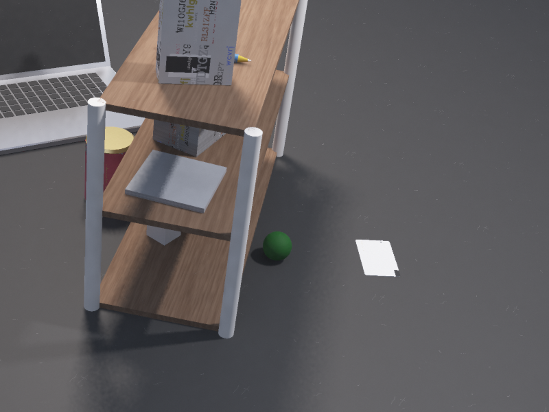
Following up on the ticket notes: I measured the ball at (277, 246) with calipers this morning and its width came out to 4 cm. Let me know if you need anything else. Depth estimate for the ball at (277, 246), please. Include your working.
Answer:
Physical size ≈ 4.0 cm (your figure)
Opposite edges: (263, 246), (291, 246)
Size in the image = 291 - 263 = 28 px
Focal length ≈ 910 px
Distance = focal length · physical size / size in the image = 910 · 4.0 / 28 = 130.0 cm
